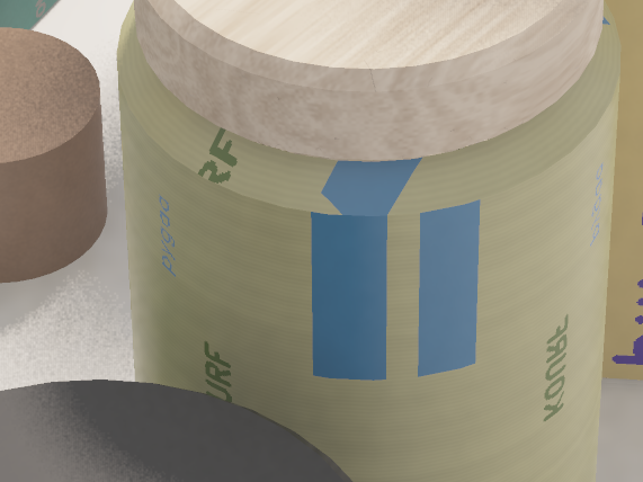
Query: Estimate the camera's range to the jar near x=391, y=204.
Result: About 0.472 m
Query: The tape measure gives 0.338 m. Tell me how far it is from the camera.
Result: 0.338 m
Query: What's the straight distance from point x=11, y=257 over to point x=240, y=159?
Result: About 0.113 m
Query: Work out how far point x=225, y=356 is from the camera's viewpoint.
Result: About 0.356 m
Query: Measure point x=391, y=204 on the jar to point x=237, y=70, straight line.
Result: About 0.019 m
